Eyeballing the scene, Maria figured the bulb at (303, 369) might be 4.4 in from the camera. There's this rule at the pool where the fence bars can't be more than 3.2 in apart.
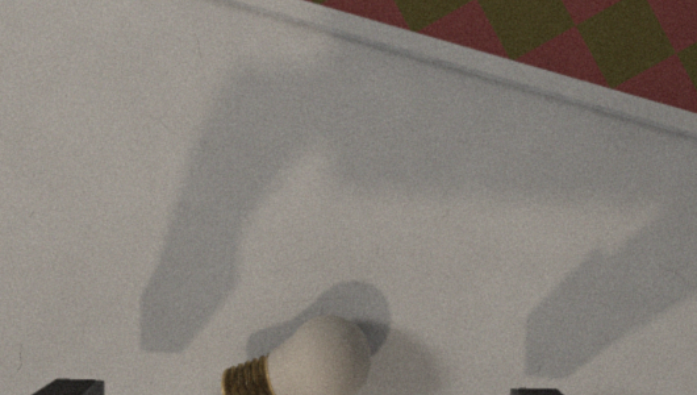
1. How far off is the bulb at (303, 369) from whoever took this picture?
Approx. 5.1 in
